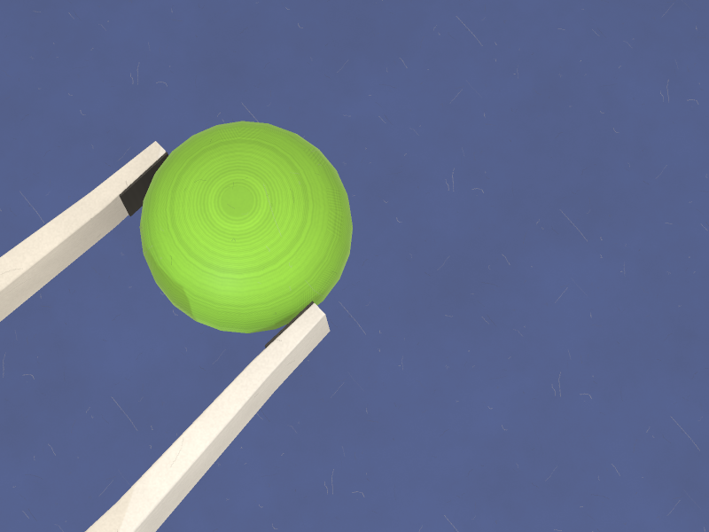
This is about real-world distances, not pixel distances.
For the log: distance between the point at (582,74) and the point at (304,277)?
40.6 inches.
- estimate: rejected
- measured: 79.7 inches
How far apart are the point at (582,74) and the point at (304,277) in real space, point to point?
79.7 inches.
